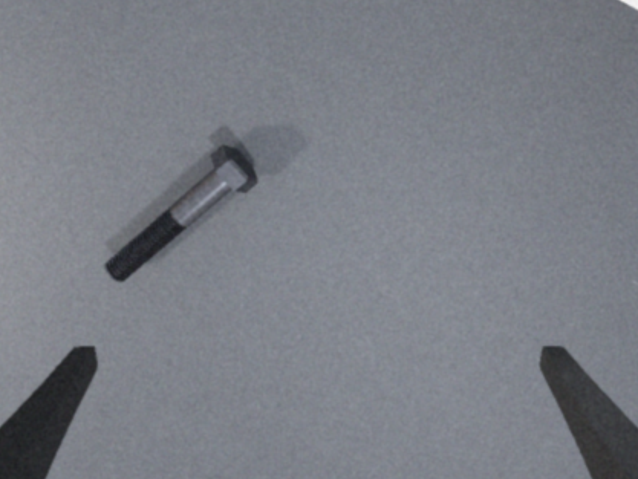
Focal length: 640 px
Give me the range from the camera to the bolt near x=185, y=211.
7 inches or so.
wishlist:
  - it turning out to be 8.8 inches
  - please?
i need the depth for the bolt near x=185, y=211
I'd estimate 7 inches.
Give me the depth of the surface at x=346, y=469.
Maybe 8.9 inches.
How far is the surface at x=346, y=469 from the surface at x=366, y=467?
The distance is about 0.3 inches.
